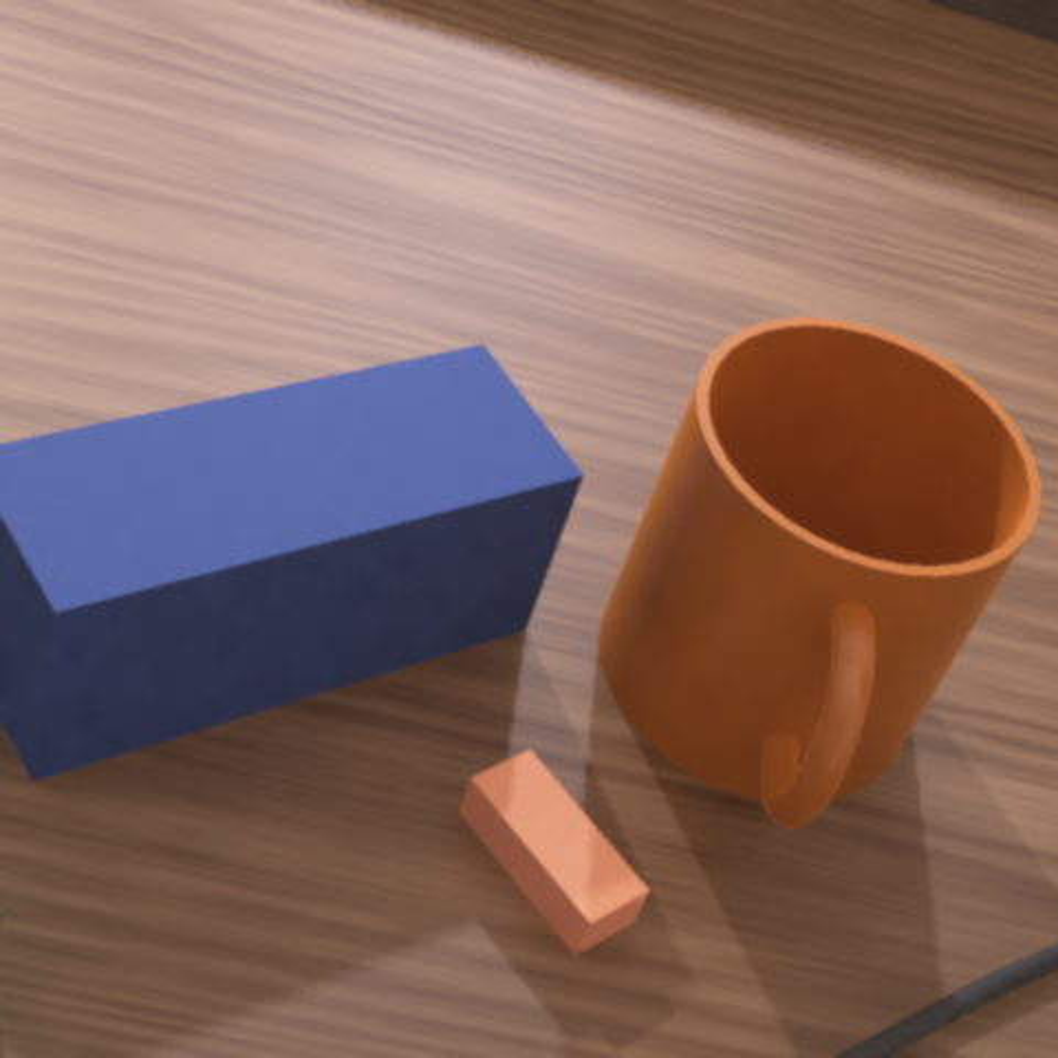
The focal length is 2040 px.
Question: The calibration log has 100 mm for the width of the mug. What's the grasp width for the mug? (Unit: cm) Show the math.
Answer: True size = 10.0 cm (from the question)
Answer: 10.0 cm
